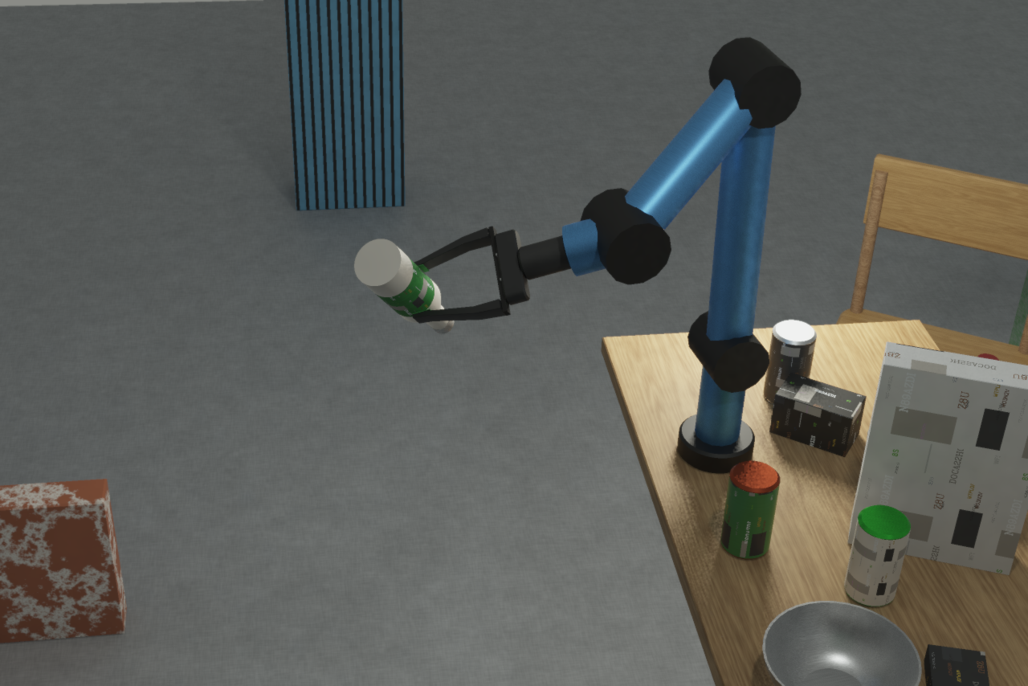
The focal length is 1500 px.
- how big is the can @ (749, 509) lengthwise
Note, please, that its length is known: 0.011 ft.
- Roughly 0.4 ft. The 0.011 ft figure must have the wrong number or unit.
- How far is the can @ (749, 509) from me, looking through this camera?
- 6.4 ft
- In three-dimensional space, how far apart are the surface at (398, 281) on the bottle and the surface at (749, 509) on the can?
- 1.8 ft
